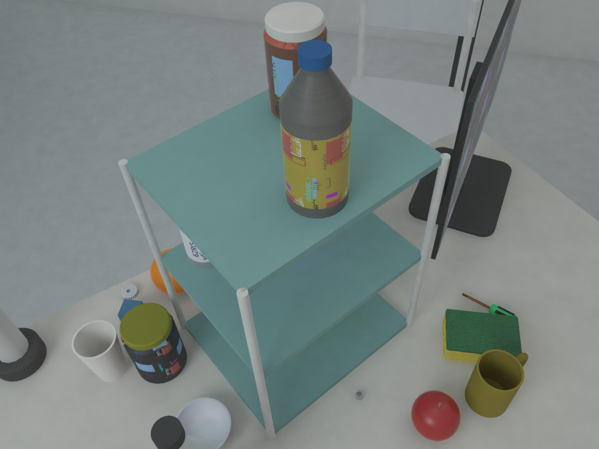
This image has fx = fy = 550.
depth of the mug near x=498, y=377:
84.9 centimetres.
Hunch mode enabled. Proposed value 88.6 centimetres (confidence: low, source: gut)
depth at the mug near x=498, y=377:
84.9 centimetres.
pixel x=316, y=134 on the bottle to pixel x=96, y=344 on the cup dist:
57.4 centimetres.
